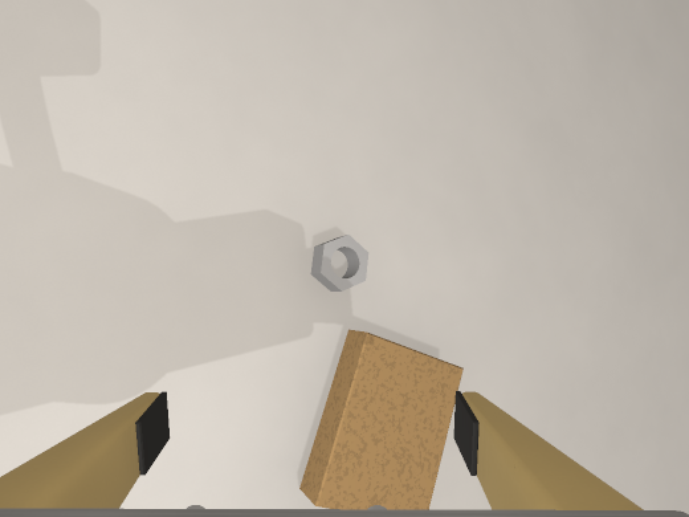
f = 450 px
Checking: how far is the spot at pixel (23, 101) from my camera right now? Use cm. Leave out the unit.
18.2
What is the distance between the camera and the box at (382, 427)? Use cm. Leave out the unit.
21.9
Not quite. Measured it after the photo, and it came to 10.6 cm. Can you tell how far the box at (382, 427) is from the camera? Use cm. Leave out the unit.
10.6
